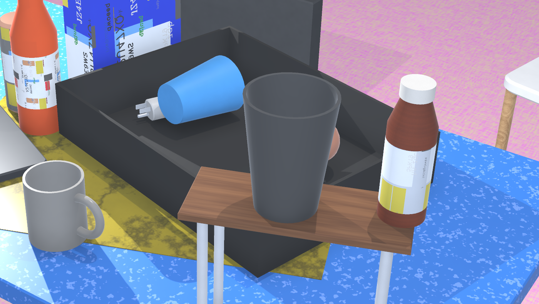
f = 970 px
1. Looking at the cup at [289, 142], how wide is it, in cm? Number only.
7.2
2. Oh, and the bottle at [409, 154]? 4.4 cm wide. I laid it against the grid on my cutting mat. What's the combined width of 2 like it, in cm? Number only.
8.8
